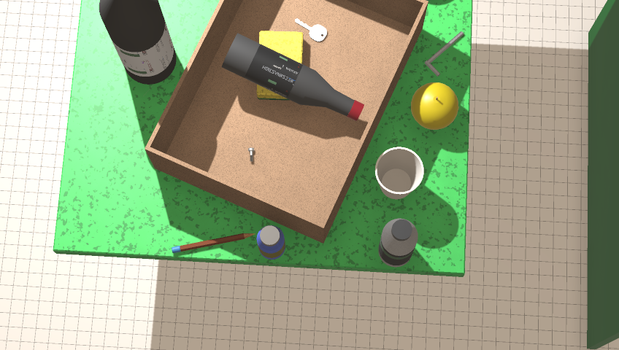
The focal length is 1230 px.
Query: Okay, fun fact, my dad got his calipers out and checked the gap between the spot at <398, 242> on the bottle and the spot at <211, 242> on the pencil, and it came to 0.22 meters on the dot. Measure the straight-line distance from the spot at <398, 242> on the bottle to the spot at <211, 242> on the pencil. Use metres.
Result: No need to estimate: it's 0.22 meters.
